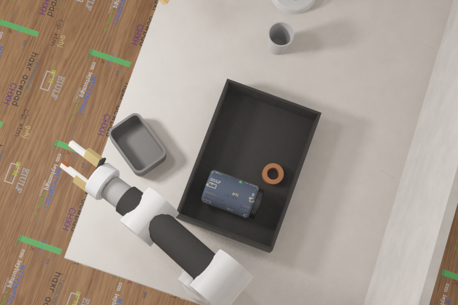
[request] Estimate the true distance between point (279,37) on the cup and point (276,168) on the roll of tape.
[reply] 0.36 m
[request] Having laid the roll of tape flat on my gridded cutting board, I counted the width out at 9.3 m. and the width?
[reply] I think there's been a mix-up: it looks like 0.05 m, not 9.3 m.
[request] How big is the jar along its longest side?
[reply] 0.14 m
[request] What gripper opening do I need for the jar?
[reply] 0.09 m
